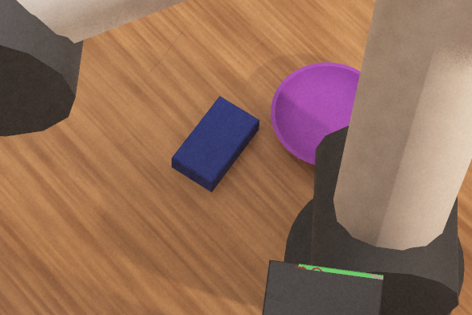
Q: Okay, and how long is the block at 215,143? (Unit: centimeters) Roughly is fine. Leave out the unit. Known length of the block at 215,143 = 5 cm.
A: 5
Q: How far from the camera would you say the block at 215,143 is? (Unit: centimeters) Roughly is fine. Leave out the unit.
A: 79
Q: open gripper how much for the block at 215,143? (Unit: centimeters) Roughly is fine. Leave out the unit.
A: 3
